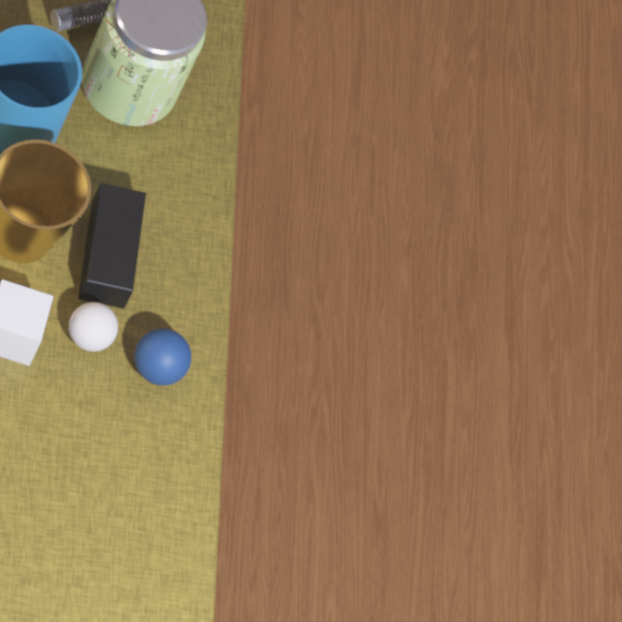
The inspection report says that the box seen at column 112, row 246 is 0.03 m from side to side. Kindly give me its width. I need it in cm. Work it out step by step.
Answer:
True size ≈ 3.0 cm (given)
There's nothing to calculate: the width is 3.0 cm.
